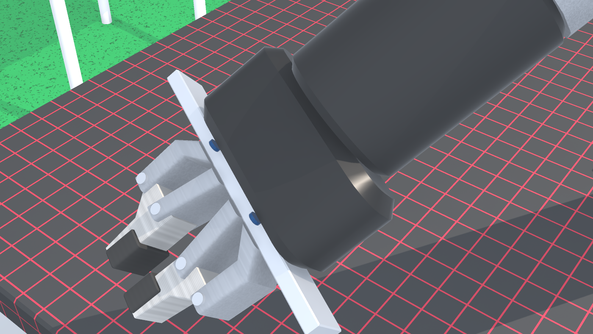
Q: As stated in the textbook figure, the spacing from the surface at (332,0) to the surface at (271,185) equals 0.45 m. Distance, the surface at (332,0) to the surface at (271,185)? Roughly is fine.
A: 0.45 m
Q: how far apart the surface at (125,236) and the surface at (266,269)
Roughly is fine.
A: Roughly 0.06 m
